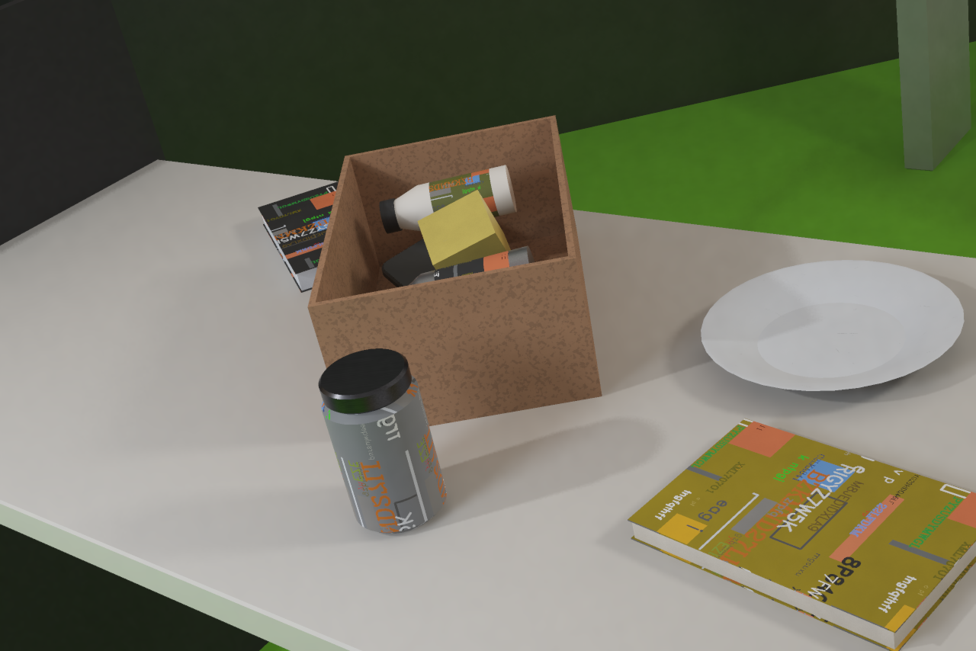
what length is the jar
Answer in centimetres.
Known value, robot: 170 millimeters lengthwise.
The span of the jar along its longest direction is 17 cm.
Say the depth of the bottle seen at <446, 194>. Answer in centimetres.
Along the camera's viewing axis, the bottle seen at <446, 194> is 154 cm out.
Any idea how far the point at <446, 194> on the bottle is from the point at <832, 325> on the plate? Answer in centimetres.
In the real scene, the point at <446, 194> on the bottle and the point at <832, 325> on the plate are separated by 47.2 cm, point to point.
